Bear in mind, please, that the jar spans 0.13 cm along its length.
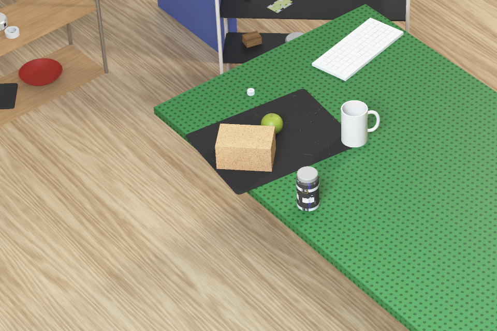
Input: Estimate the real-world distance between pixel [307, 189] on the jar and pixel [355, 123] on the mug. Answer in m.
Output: Approx. 0.31 meters.
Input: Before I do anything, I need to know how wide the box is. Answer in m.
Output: Approx. 0.17 meters.
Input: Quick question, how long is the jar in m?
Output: 0.13 cm can't be right. It looks like about 0.13 meters.
